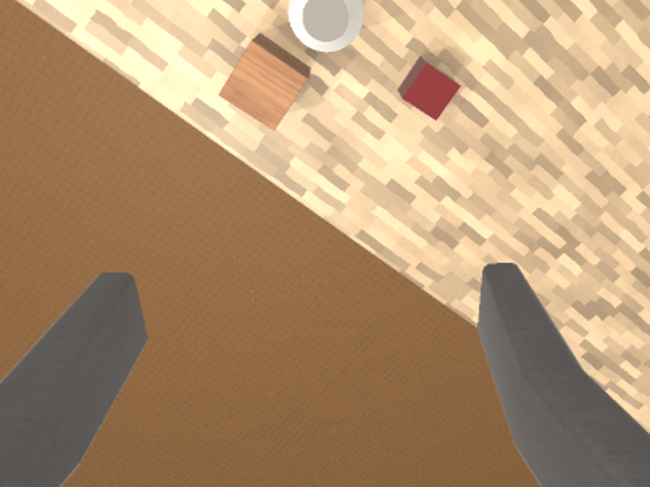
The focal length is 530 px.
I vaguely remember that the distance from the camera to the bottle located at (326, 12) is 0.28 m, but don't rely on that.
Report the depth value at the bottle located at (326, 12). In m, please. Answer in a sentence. The distance from the camera to the bottle located at (326, 12) is 0.331 m.
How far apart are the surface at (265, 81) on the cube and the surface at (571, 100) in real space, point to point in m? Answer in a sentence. From the surface at (265, 81) on the cube to the surface at (571, 100) it is 0.278 m.
